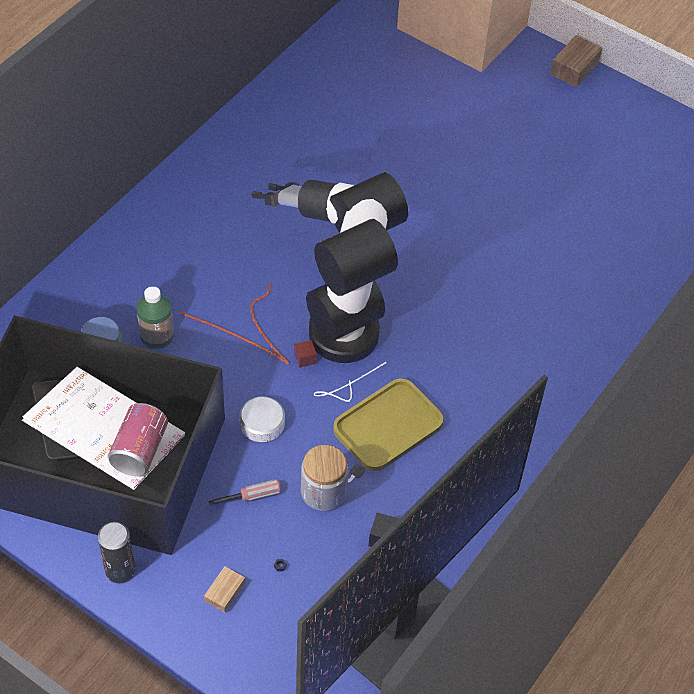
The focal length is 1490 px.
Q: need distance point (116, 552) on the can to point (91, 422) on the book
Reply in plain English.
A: Roughly 0.27m in a straight line.
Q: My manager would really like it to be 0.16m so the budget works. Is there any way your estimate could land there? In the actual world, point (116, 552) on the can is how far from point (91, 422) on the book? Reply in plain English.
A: Somewhere around 0.27m.
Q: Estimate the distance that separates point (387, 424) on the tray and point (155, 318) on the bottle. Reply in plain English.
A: approx 0.48m
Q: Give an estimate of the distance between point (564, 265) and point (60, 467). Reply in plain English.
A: That's roughly 1.1m.
